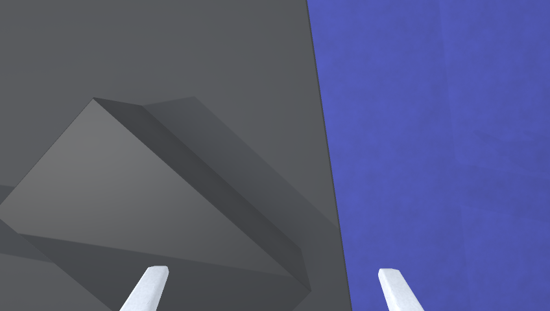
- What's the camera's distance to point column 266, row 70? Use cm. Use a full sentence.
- The range from the camera to point column 266, row 70 is 28 centimeters.
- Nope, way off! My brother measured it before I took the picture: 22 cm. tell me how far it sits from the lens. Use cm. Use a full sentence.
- Measured from the camera, point column 266, row 70 is 22 centimeters away.
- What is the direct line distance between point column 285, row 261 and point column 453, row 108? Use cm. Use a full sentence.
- The Euclidean distance from point column 285, row 261 to point column 453, row 108 measures 84.6 centimeters.
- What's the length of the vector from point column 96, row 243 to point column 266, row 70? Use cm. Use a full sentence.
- From point column 96, row 243 to point column 266, row 70 it is 15.8 centimeters.
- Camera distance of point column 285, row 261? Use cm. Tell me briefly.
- The depth at point column 285, row 261 is 18 centimeters.
